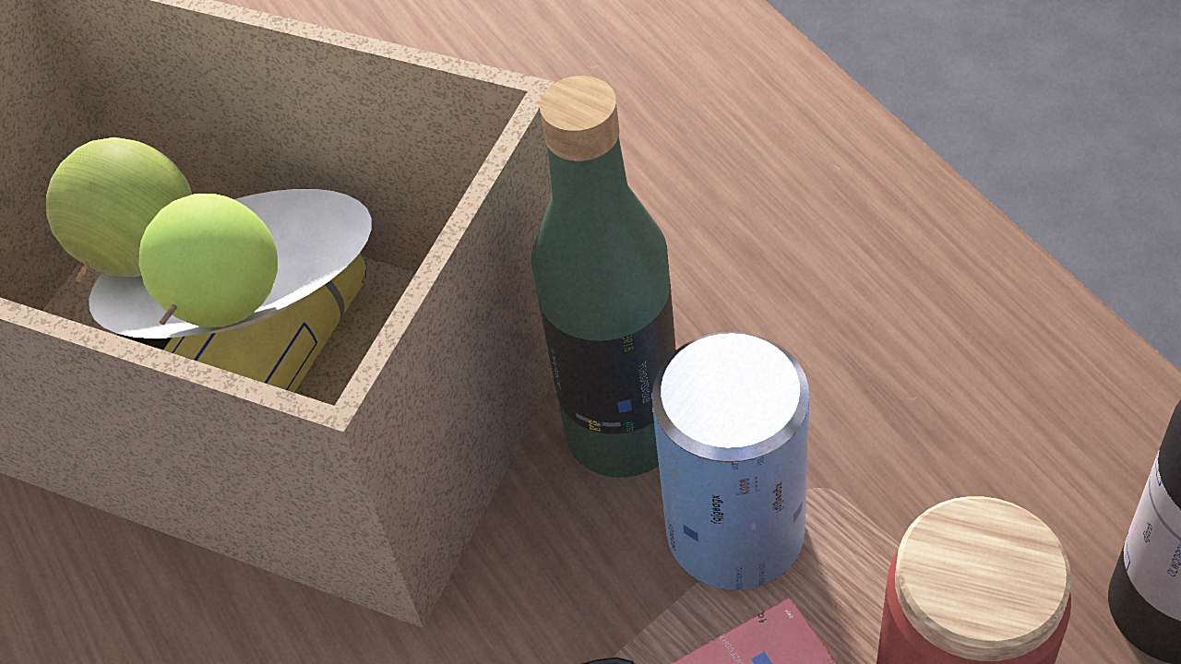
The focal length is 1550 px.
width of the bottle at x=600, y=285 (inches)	2.3
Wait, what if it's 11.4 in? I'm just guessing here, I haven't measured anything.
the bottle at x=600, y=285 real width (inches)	2.3
